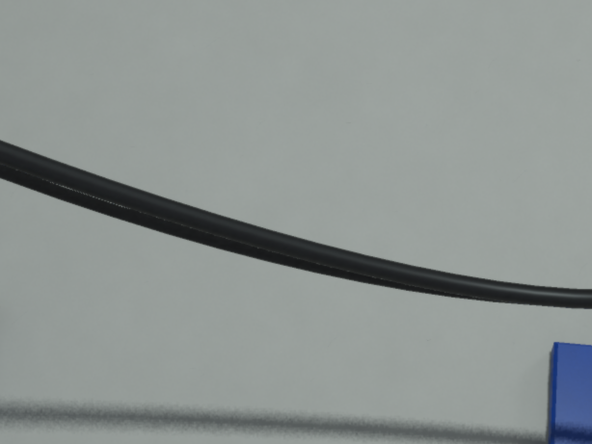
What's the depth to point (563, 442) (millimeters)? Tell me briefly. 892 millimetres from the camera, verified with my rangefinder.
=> 892 millimetres, going by the figure you gave.
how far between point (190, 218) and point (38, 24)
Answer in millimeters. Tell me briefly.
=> 470 millimetres
